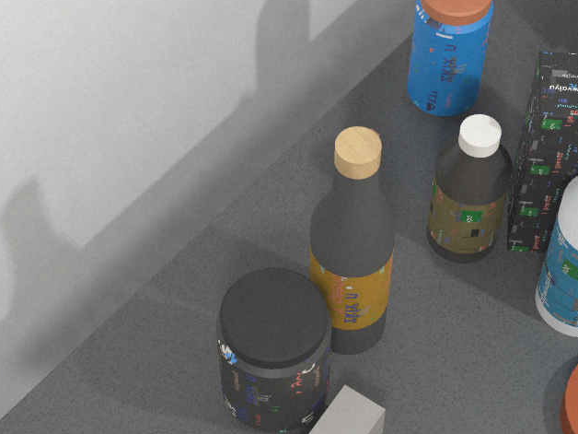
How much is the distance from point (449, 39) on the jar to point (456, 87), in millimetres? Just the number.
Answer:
62
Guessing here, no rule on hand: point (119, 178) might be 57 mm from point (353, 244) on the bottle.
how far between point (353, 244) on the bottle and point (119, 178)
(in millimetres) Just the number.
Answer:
393
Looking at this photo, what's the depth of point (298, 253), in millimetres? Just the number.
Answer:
1113
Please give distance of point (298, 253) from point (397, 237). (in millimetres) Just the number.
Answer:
82
